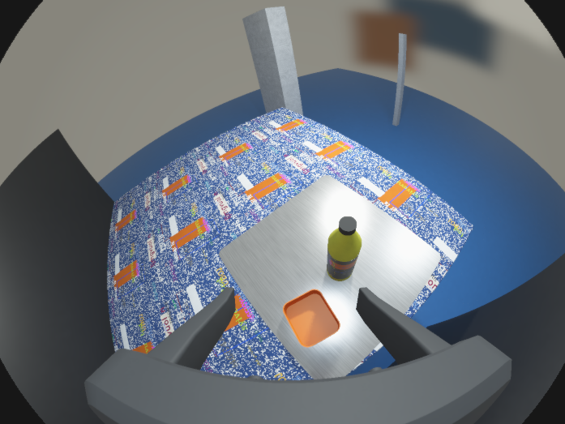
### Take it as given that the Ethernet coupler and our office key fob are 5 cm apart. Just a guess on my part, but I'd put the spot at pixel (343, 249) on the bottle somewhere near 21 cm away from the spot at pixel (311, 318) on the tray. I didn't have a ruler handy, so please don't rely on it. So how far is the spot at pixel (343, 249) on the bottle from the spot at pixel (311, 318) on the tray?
19 cm.

